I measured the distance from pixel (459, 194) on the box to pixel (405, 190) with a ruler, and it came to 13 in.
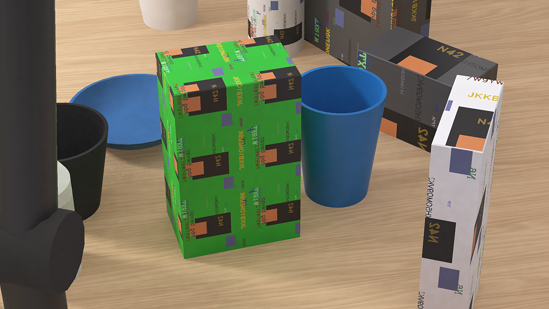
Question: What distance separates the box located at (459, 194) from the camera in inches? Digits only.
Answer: 38.8

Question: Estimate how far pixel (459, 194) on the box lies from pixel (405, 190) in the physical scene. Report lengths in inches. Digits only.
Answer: 13

